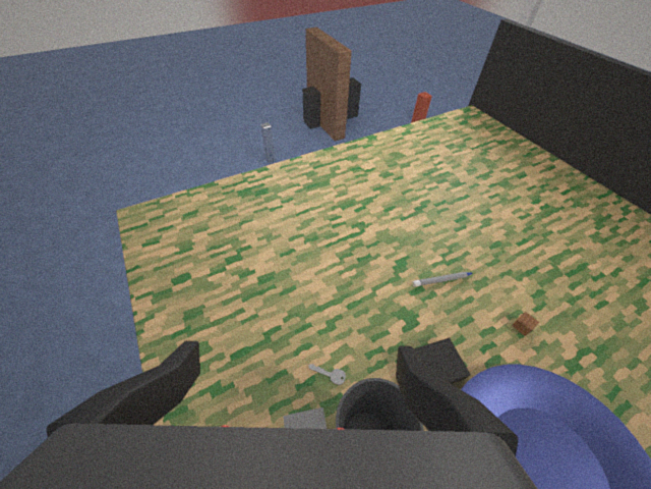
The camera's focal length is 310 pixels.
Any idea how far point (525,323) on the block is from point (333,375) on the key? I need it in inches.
11.6 inches
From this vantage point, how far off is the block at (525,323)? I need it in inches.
18.2 inches
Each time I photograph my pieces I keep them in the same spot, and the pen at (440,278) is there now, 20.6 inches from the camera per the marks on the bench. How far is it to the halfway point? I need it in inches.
10.3 inches
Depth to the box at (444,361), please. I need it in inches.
16.7 inches
